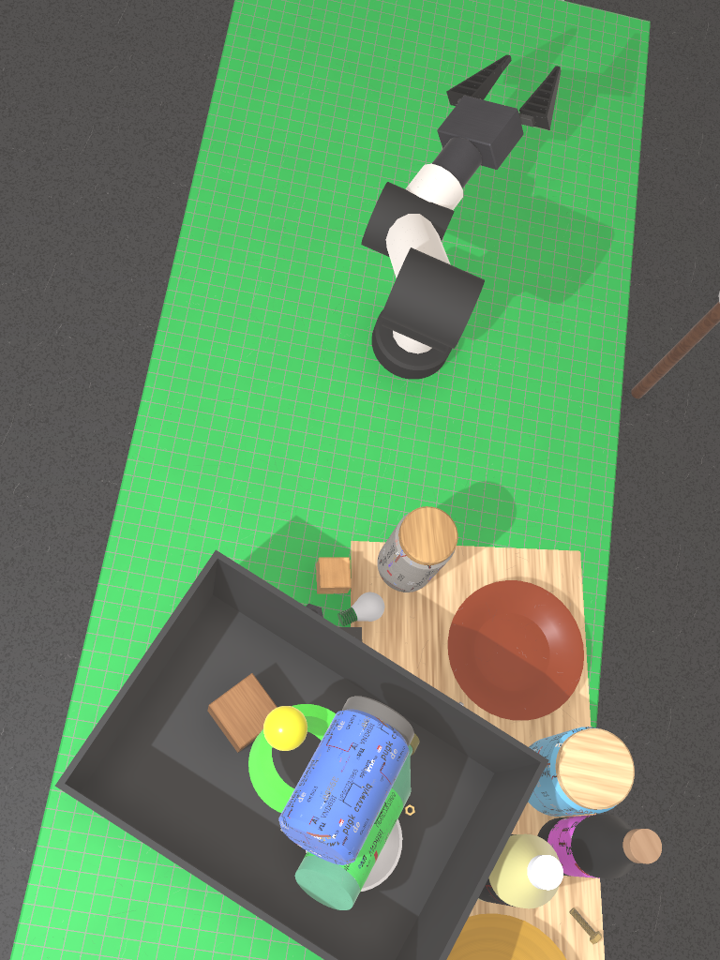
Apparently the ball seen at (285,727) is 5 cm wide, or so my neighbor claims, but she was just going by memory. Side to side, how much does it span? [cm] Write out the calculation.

Distance: about 106.5 cm
Opposite edges: (263, 728), (307, 728)
Size in pixels = 307 - 263 = 44 px
Focal length: about 1110 px
True size = distance * size in pixels / focal length = 106.5 * 44 / 1110 = 4.2 cm
